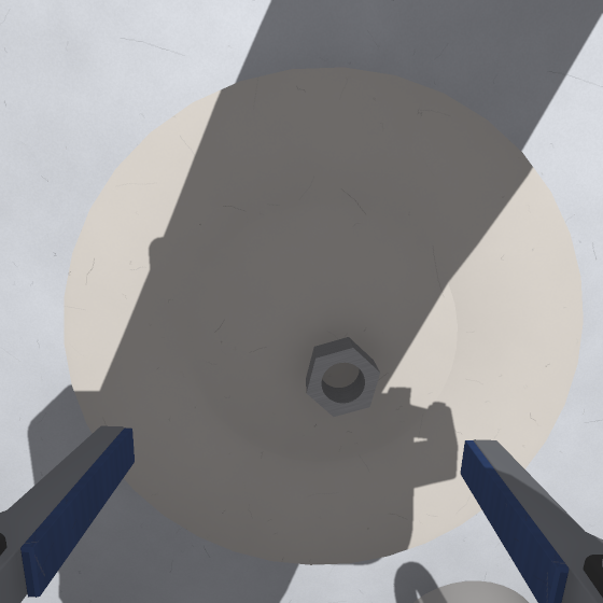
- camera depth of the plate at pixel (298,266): 15cm
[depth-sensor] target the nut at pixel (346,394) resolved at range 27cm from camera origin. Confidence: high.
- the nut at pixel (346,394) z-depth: 27cm
